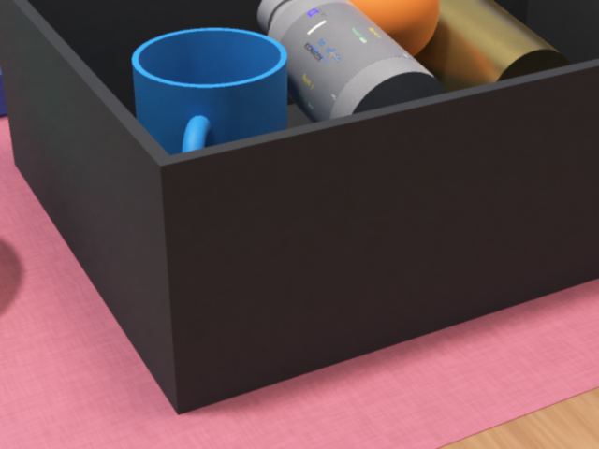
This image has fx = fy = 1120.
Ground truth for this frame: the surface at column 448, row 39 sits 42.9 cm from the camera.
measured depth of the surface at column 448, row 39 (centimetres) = 42.9
